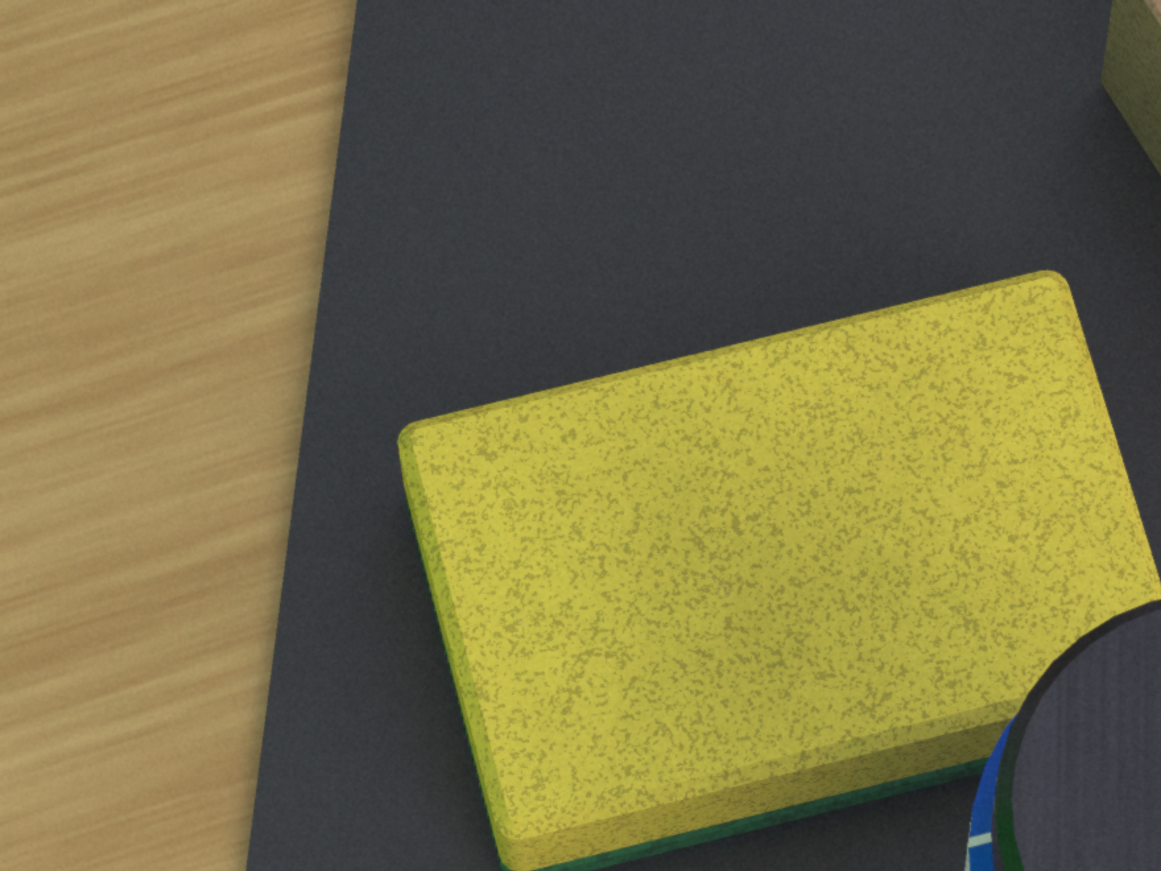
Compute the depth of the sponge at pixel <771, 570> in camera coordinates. 79 centimeters
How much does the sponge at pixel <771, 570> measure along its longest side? 10.1 centimeters
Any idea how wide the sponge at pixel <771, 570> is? 6.9 centimeters
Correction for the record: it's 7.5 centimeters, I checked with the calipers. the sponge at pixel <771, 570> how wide 7.5 centimeters
